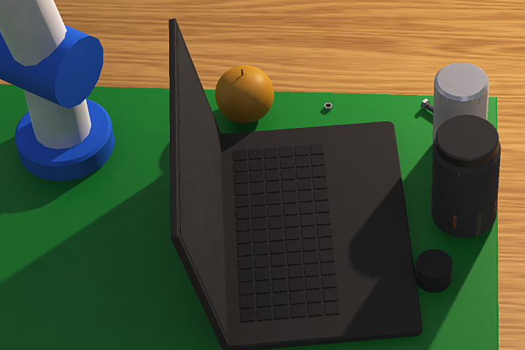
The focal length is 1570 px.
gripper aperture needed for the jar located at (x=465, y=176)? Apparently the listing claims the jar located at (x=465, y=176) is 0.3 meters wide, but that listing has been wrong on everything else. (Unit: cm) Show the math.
Distance from the camera ≈ 179.7 cm
Edge pixels: (432, 175), (498, 176)
Apparent size = √((498 − 432)² + (176 − 175)²) = 66 px
Real size = distance from the camera × apparent size ÷ focal length = 179.7 × 66 ÷ 1570 = 7.6 cm
